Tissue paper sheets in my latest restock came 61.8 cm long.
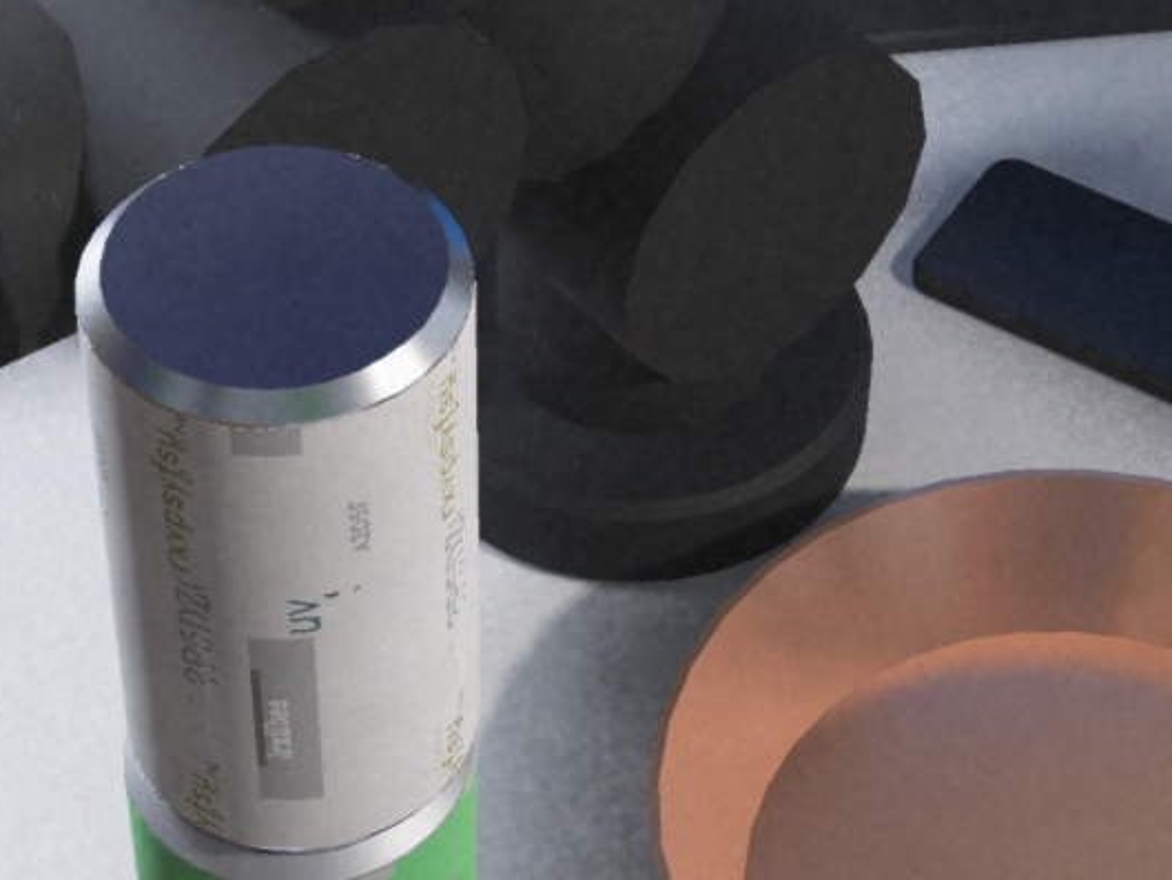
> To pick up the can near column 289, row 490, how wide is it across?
approximately 6.4 cm
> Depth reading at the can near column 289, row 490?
approximately 59.3 cm
